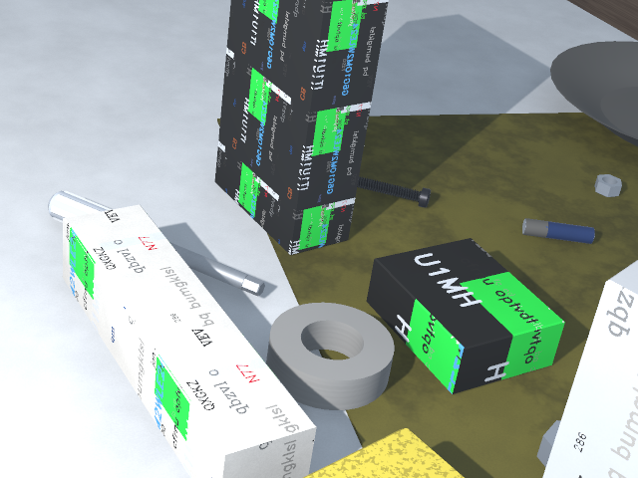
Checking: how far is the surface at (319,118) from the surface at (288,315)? 11.2 cm
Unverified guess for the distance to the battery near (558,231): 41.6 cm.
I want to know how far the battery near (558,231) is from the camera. 70.6 cm
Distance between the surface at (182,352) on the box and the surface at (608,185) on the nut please 37.2 cm
